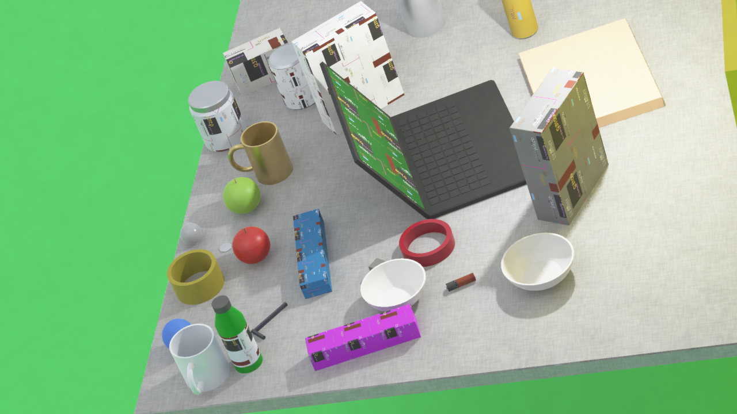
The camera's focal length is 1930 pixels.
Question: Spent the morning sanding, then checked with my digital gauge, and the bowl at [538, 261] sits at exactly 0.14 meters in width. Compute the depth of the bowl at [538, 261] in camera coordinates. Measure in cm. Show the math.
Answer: True size = 14.0 cm (as stated)
Edges: (506, 277), (571, 245)
Size in the image = √((571 − 506)² + (277 − 245)²) = 72 px
Distance from the camera = focal length × true size / size in the image = 1930 × 14.0 / 72 = 375.3 cm
